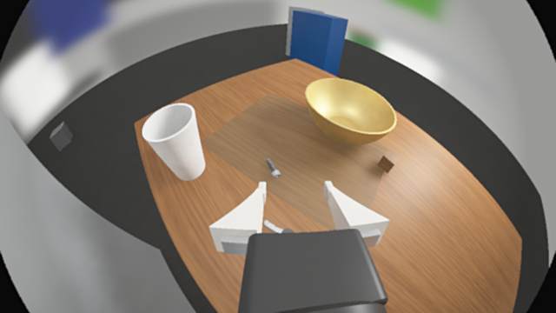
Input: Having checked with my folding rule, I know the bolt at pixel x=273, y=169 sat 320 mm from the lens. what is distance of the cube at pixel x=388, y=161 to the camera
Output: It's 321 mm away.
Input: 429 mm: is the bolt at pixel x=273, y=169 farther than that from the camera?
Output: nope
